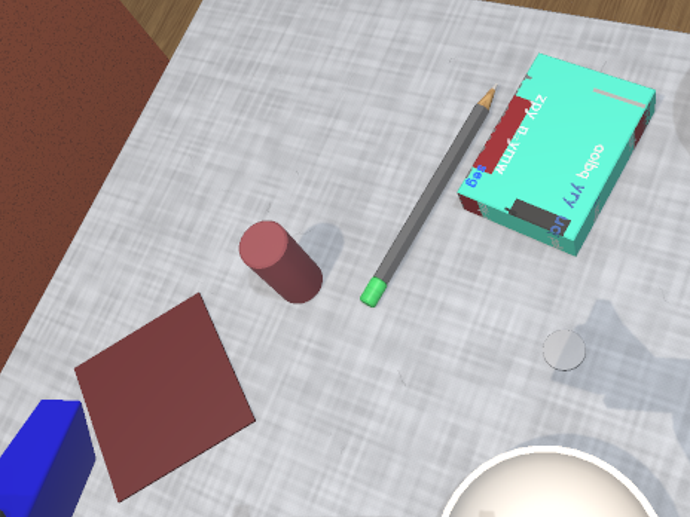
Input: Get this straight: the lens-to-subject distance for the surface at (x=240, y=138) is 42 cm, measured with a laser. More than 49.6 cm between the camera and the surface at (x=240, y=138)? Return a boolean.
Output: False
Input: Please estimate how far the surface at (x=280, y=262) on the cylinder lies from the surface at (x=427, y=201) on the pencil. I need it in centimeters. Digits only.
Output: 7.4
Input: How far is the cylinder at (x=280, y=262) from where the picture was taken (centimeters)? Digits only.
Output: 33.6
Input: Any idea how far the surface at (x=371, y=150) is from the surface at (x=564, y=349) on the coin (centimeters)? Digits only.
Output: 13.2
